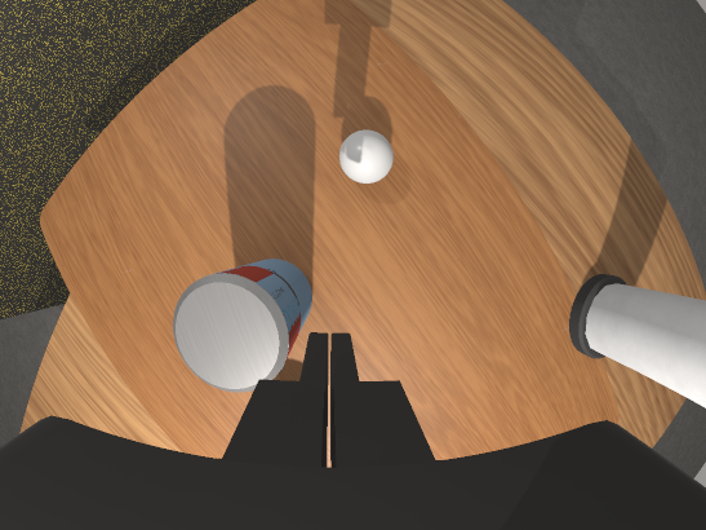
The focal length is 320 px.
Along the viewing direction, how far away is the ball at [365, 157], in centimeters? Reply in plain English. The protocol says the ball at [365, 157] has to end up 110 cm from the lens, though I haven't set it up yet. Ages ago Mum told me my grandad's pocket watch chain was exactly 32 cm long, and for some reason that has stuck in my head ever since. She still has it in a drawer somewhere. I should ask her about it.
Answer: Measured from the camera, the ball at [365, 157] is 22.3 cm away.
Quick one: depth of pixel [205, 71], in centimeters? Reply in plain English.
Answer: The depth of pixel [205, 71] is 25.3 cm.
